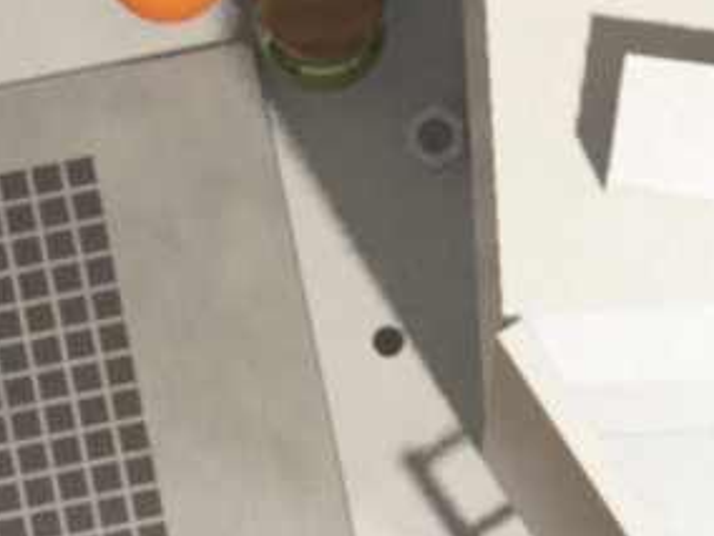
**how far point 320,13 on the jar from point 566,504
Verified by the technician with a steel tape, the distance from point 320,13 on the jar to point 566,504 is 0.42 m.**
0.42 m

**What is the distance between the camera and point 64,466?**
2.53 m

